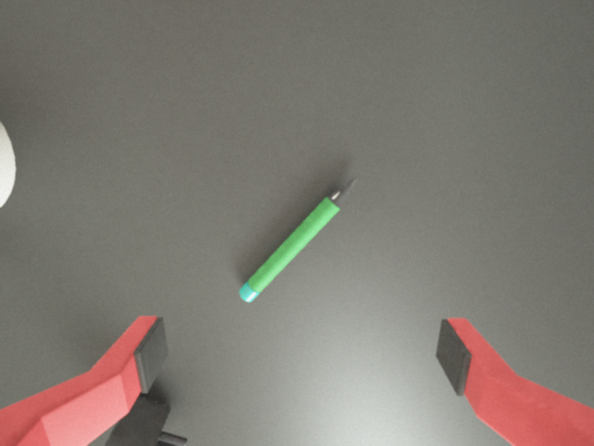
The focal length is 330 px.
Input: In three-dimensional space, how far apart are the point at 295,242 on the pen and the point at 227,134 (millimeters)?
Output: 62
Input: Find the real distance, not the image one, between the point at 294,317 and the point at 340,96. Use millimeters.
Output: 122
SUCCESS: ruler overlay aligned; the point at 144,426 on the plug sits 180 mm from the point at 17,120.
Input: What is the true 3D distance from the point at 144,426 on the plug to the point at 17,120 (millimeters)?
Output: 180
